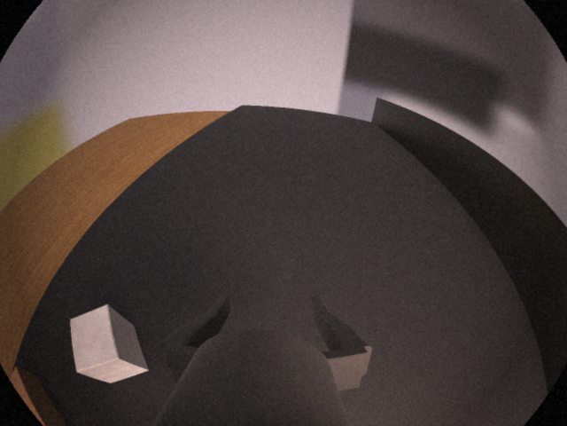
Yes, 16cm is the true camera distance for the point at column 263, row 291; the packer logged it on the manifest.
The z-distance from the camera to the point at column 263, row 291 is 16cm.
